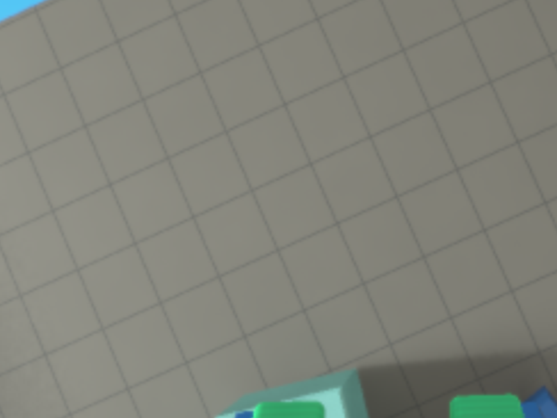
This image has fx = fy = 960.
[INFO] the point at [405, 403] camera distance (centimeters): 43.3
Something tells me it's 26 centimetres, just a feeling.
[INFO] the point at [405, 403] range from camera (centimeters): 43.3
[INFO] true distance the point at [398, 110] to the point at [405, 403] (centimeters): 13.4
